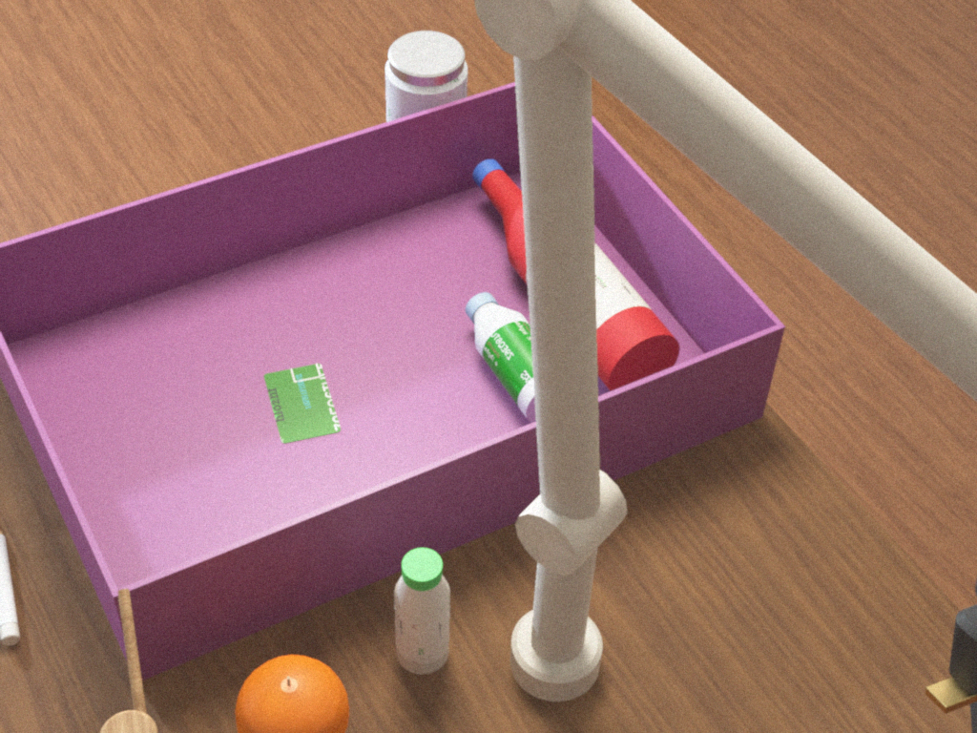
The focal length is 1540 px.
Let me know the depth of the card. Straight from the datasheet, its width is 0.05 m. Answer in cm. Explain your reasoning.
True size ≈ 5.0 cm (given)
Opposite edges: (273, 411), (329, 395)
Size in pixels = √((329 - 273)² + (411 - 395)²) = 58 px
Distance from the camera = focal length · true size / size in pixels = 1540 · 5.0 / 58 = 132.8 cm
